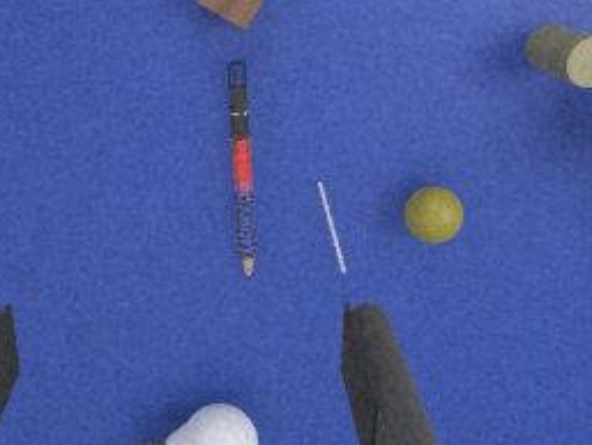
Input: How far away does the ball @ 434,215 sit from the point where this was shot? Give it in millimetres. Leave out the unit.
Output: 390
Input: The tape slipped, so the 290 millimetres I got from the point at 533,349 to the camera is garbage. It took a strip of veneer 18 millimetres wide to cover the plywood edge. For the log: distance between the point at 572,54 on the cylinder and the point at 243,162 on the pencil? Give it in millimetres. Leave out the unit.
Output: 167
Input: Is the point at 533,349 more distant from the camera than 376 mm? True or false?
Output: true
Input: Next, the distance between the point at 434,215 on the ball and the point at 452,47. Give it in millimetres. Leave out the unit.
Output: 88
